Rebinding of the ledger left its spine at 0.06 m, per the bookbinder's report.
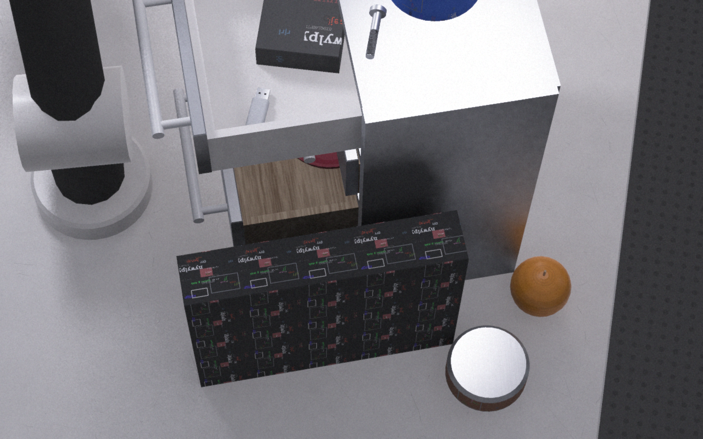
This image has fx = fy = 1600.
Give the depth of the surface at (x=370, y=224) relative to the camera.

1.5 m.

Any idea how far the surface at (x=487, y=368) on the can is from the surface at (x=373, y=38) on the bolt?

0.41 m.

